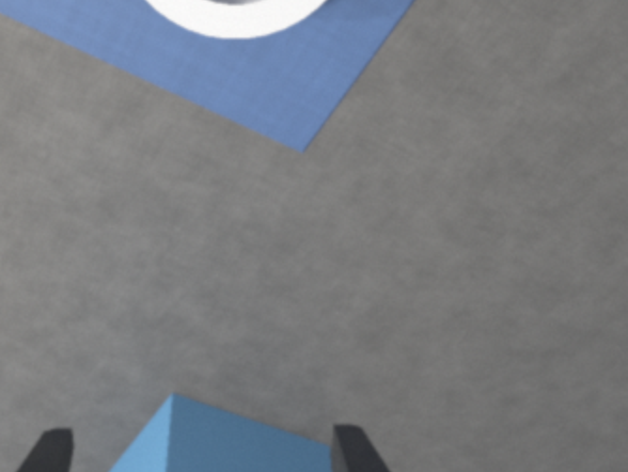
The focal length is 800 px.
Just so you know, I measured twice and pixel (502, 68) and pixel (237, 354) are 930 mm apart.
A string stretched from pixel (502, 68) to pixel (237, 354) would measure 930 mm.
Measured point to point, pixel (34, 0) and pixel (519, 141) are 1271 mm apart.
